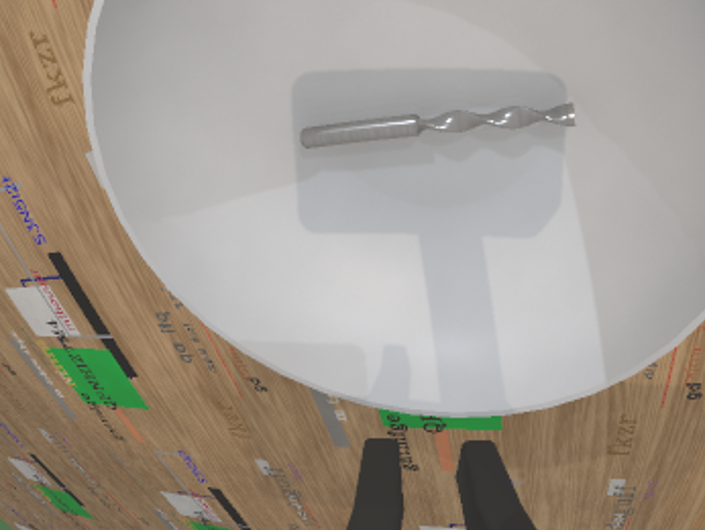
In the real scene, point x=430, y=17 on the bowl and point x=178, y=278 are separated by 5 inches, point to point.
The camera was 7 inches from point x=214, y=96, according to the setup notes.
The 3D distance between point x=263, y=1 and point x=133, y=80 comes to 2 inches.
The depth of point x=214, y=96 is 7 inches.
